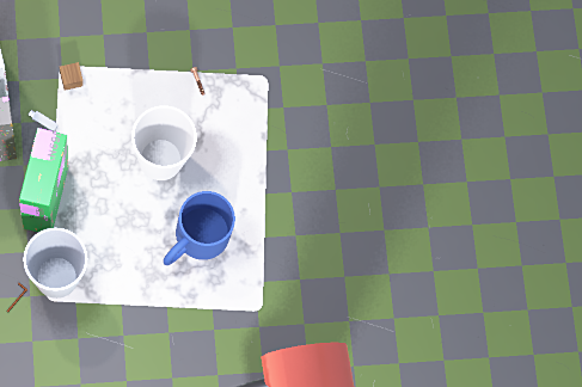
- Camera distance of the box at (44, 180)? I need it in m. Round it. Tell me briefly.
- It's about 2.2 m away.
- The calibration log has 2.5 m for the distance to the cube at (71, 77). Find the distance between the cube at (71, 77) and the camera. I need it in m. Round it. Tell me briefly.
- From what you told me, 2.5 m.
